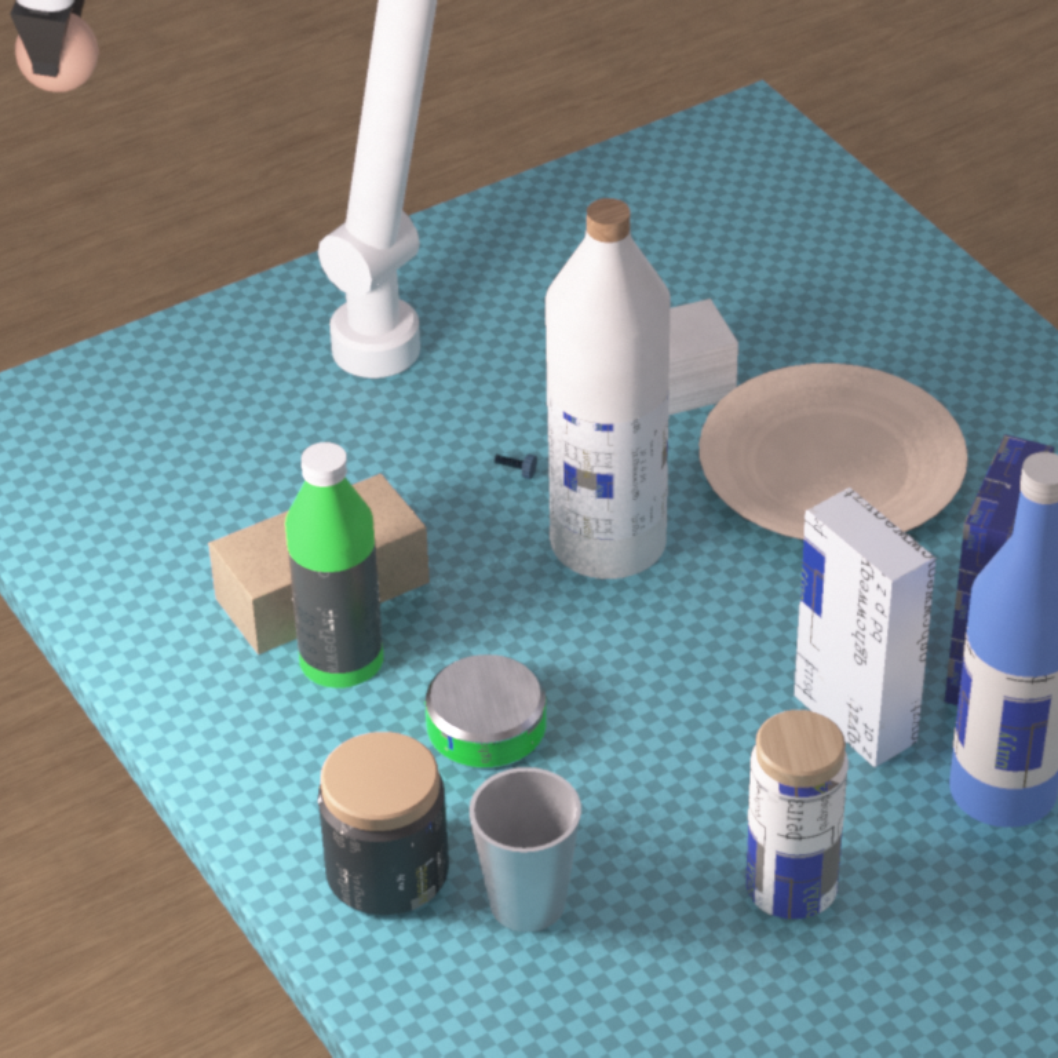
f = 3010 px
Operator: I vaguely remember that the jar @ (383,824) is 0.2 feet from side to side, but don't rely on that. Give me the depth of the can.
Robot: 6.9 feet
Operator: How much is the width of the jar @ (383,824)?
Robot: 0.3 feet
